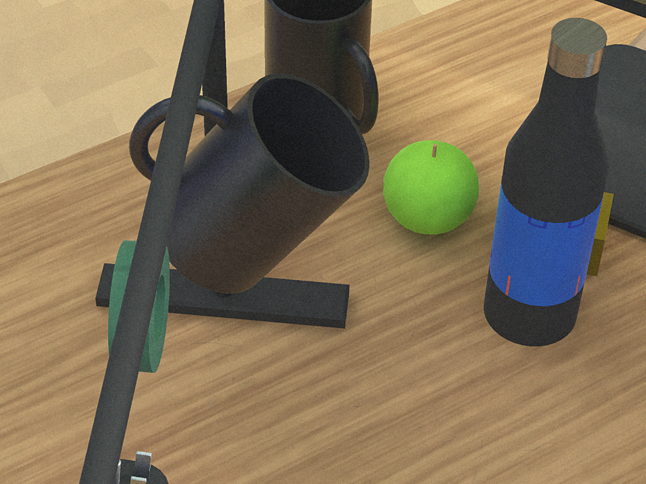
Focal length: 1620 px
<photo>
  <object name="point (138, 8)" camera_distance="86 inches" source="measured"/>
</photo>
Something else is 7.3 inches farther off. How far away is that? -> That would be 93.3 inches.
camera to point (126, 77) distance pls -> That's 82.4 inches.
